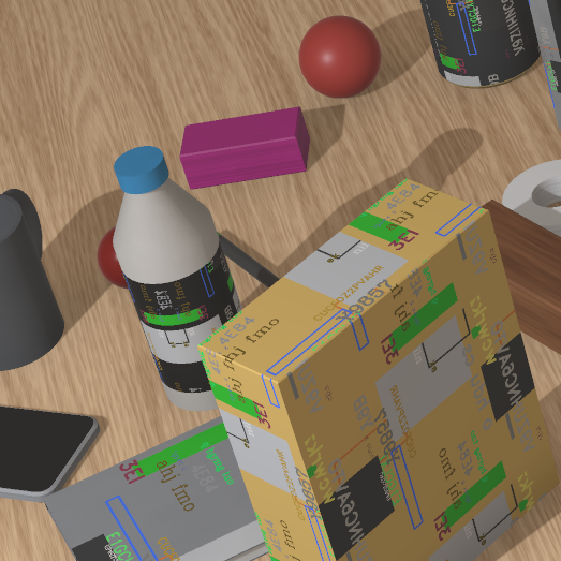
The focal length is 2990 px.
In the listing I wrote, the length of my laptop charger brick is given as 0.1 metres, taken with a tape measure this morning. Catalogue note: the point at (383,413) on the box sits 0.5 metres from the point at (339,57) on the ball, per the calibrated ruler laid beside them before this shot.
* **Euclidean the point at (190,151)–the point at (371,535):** 0.5 metres
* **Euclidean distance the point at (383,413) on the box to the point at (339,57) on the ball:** 0.5 metres
